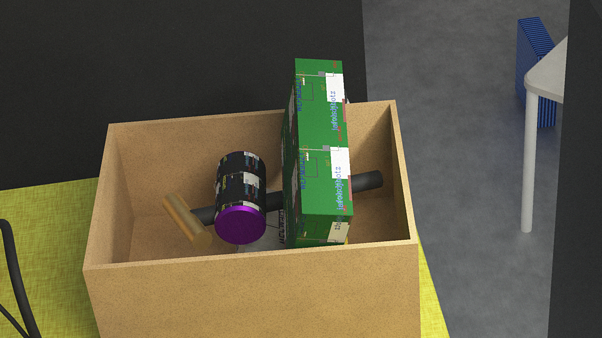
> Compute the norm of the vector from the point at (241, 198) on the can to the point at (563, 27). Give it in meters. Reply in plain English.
Measured point to point, the point at (241, 198) on the can and the point at (563, 27) are 2.45 m apart.
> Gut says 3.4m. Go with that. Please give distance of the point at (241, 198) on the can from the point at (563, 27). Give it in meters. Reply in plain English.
Measured point to point, the point at (241, 198) on the can and the point at (563, 27) are 2.45 m apart.
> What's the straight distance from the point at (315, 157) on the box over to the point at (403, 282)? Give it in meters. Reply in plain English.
The point at (315, 157) on the box and the point at (403, 282) are 0.19 m apart.
